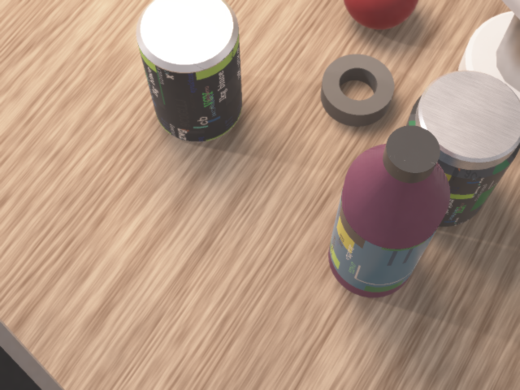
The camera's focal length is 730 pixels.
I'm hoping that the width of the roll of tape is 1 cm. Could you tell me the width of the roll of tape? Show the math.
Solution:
Distance: about 60.9 cm
Edge pixels: (321, 81), (391, 98)
Size in the image = sqrt((391 - 321)^2 + (98 - 81)^2) = 72 px
True size = distance * size in the image / focal length = 60.9 * 72 / 730 = 6.0 cm
